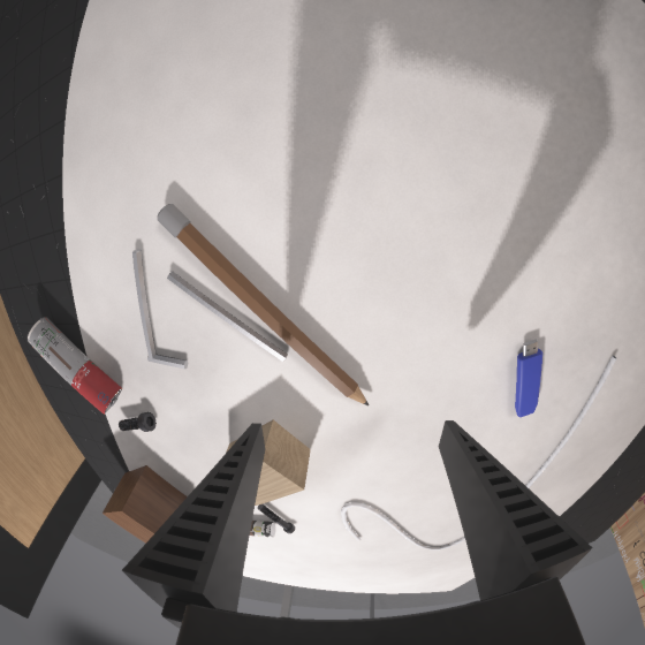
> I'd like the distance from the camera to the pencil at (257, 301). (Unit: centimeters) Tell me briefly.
Estimated at 12.2 cm.
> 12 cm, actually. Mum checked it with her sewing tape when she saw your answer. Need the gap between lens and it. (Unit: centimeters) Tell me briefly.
No need to estimate: it's 12 cm.
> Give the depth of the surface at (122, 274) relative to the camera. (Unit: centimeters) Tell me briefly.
12.9 cm from the camera.
